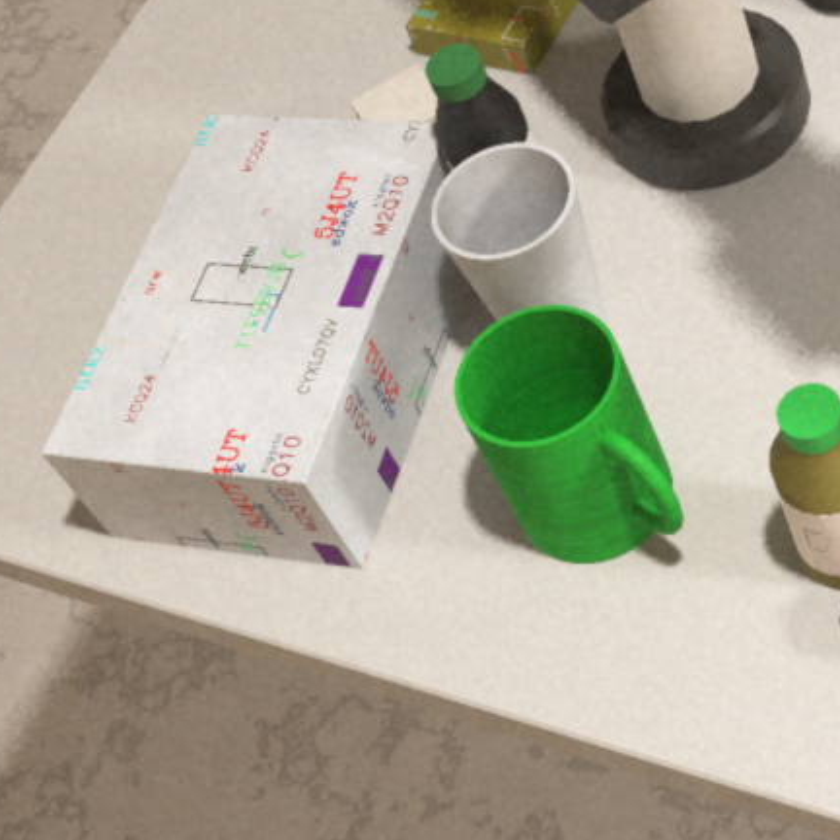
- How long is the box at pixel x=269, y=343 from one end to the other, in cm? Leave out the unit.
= 25.2
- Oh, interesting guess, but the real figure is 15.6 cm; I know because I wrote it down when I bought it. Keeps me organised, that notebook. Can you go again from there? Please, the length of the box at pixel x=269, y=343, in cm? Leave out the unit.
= 15.6
